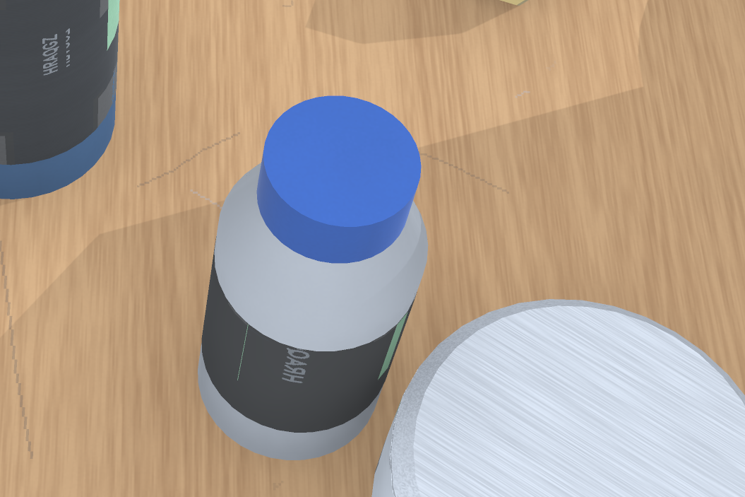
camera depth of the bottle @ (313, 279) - 30.8 centimeters
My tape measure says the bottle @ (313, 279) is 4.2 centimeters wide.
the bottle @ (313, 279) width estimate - 4.2 centimeters
